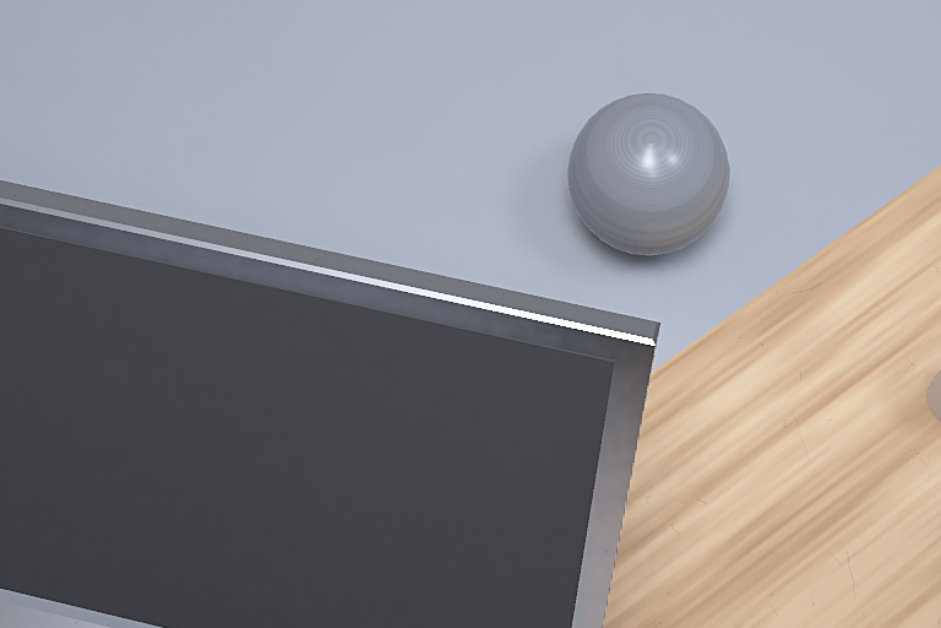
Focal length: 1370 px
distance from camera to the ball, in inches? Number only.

18.9

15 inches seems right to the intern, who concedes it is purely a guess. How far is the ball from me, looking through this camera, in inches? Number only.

18.9

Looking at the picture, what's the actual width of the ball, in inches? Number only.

2.3

